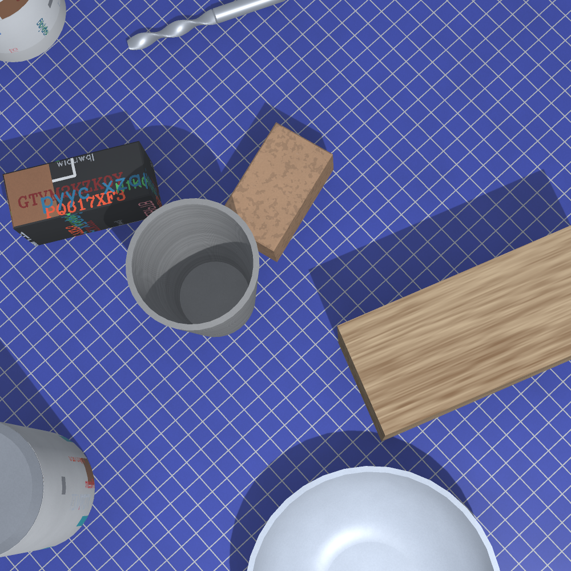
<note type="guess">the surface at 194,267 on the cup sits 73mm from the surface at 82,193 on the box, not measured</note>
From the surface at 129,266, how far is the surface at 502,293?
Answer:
~190mm
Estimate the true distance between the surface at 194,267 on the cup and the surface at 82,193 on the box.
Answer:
~79mm
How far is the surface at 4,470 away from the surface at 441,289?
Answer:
~233mm
